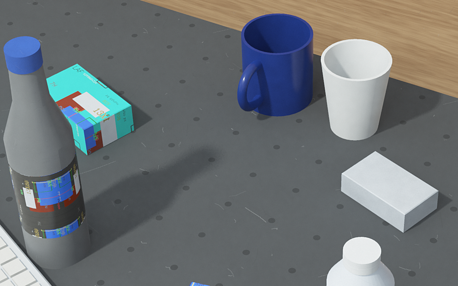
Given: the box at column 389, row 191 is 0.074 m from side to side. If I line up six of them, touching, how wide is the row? 0.444 m
